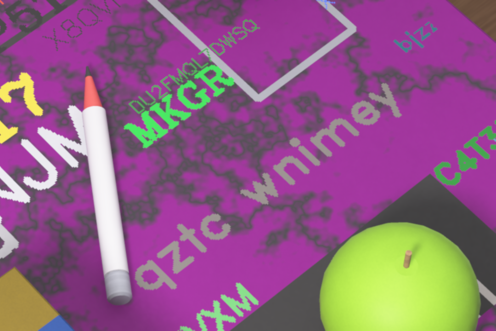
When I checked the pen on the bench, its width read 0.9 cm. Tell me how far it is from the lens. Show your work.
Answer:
True size = 0.9 cm (given)
Endpoints: (92, 187), (115, 183)
Apparent size = √((115 - 92)² + (187 - 183)²) = 23 px
Focal length ≈ 2200 px
Distance from the camera = focal length · true size / apparent size = 2200 · 0.9 / 23 = 86.1 cm
